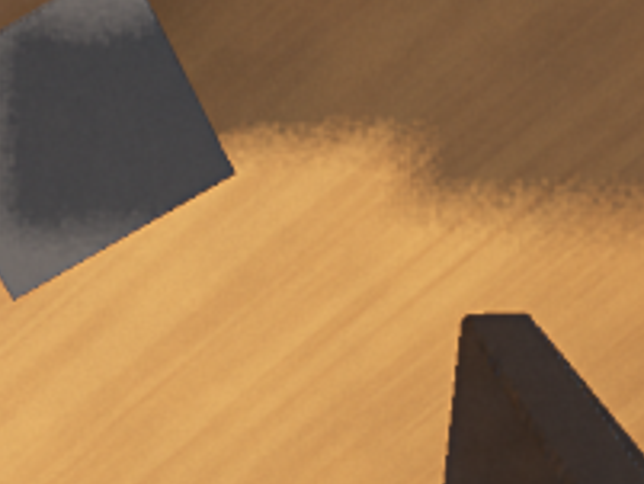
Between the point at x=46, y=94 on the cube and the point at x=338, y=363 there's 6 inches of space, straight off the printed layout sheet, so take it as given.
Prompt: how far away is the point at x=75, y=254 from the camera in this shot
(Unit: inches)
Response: 13.4

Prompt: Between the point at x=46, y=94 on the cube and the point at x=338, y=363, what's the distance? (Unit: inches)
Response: 6

